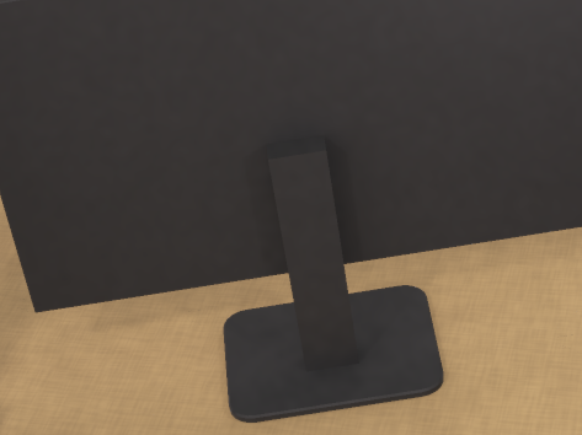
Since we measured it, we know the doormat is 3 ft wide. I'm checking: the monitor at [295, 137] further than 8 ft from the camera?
no
